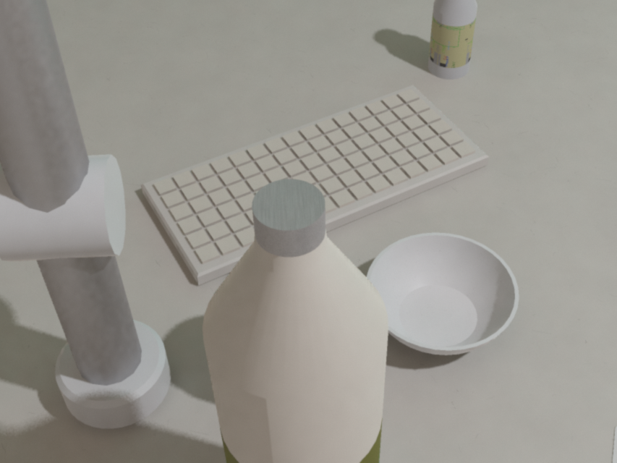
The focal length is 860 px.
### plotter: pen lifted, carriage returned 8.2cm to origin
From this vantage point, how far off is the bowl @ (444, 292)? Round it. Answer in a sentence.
Relative to the camera, the bowl @ (444, 292) sits at a depth of 71cm.

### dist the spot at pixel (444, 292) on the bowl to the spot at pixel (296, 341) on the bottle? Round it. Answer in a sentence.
From the spot at pixel (444, 292) on the bowl to the spot at pixel (296, 341) on the bottle it is 36cm.

